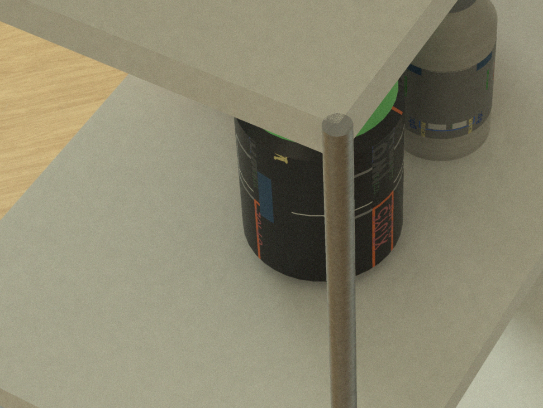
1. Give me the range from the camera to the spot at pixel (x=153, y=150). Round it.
Roughly 34 inches.
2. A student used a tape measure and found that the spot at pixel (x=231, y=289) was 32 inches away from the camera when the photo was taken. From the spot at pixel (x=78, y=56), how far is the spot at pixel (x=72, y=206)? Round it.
68 inches
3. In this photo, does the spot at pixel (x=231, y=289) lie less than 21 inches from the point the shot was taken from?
no
